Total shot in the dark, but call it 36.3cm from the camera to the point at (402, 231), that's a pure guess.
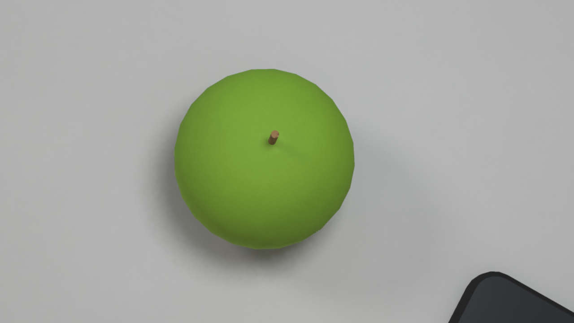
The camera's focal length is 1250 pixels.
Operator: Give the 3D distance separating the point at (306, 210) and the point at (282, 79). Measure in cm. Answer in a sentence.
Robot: That's roughly 4.5cm.
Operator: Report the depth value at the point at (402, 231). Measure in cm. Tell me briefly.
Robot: Looks like 45.9cm.
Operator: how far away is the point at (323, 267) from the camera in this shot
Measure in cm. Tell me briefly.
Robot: Somewhere near 45.3cm.
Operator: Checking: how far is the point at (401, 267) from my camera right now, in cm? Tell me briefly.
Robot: Somewhere near 45.6cm.
